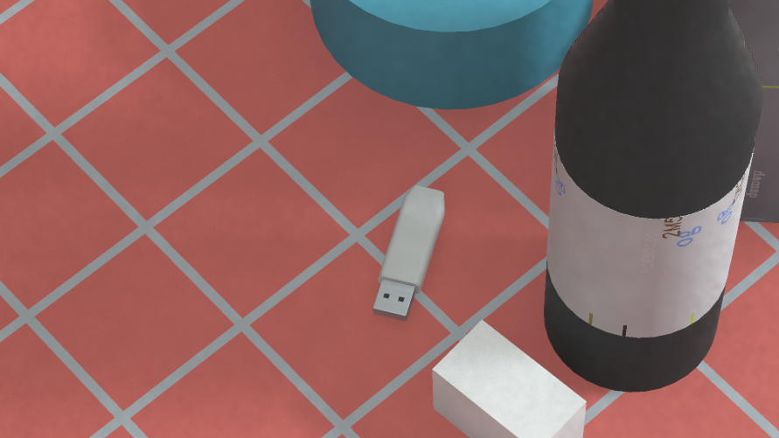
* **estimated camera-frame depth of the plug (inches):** 31
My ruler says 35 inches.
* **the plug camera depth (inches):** 35
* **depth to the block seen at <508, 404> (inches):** 33
